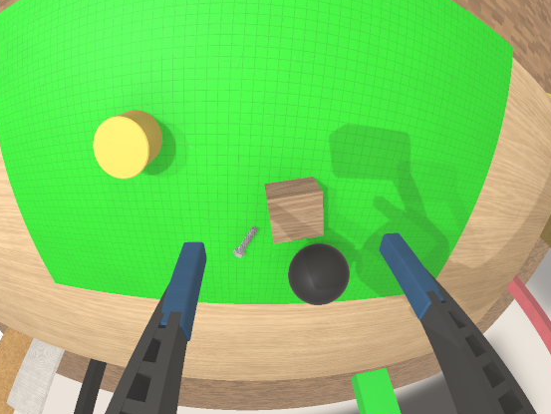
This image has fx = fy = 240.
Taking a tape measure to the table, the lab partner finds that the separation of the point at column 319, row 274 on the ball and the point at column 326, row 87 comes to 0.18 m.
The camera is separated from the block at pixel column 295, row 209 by 0.223 m.
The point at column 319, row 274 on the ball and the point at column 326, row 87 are 0.18 m apart.
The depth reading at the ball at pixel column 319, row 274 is 0.235 m.
